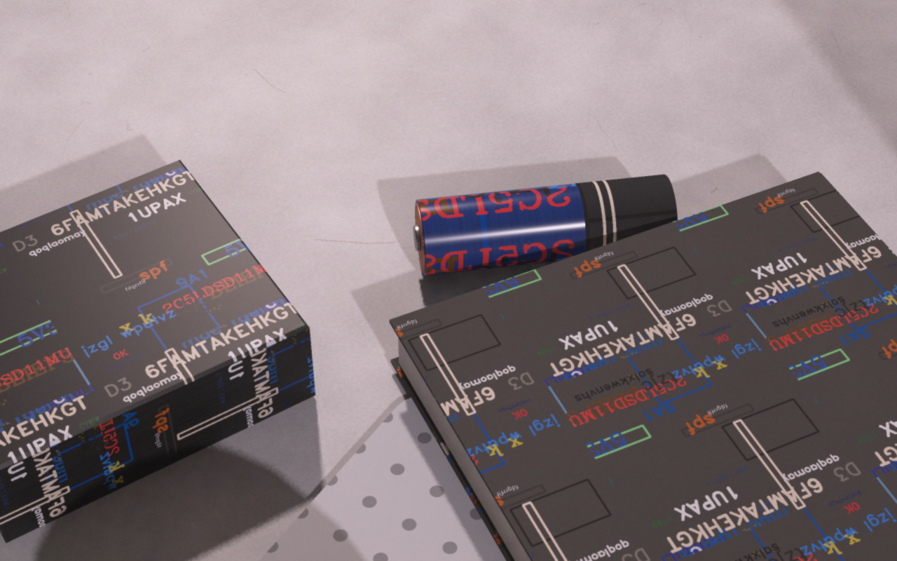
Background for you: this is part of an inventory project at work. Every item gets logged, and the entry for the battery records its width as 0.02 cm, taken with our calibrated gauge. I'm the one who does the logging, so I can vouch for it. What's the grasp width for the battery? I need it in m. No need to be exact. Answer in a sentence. 0.02 cm can't be right. It looks like about 0.02 m.
